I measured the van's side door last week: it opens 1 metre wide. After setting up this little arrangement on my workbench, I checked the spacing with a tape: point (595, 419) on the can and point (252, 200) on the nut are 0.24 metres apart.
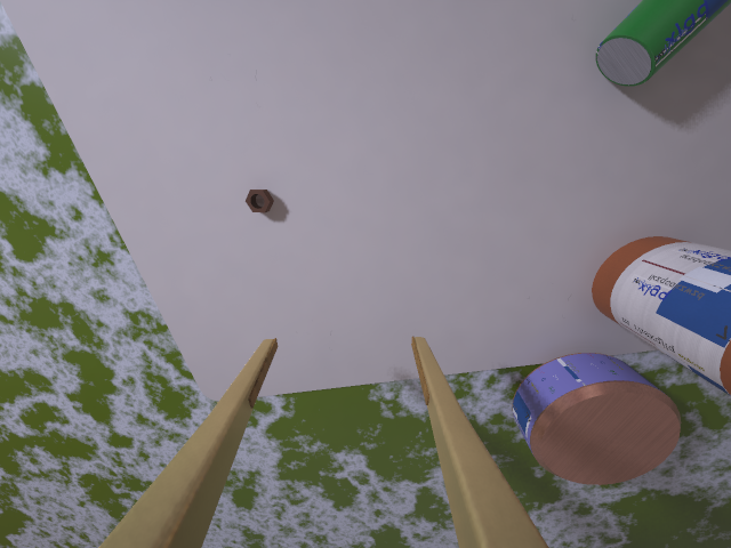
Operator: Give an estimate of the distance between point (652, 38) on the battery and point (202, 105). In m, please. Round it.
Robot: 0.21 metres
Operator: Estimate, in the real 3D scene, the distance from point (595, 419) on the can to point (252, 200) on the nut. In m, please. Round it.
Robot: 0.24 metres
